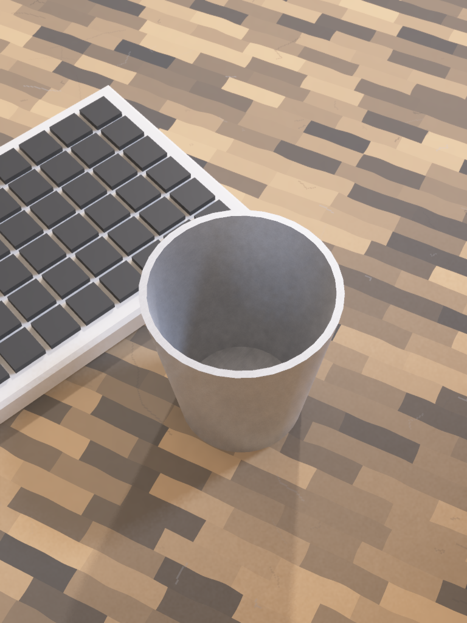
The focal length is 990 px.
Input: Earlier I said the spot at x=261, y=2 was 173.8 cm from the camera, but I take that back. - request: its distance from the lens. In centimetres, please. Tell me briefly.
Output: Depth: 59.4 cm.
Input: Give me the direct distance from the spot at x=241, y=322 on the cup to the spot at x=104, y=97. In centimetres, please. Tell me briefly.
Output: approx 16.2 cm
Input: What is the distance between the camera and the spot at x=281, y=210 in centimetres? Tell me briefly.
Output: Estimated at 50.3 cm.
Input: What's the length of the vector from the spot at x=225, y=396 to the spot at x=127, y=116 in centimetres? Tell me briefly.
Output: Around 20.9 cm.
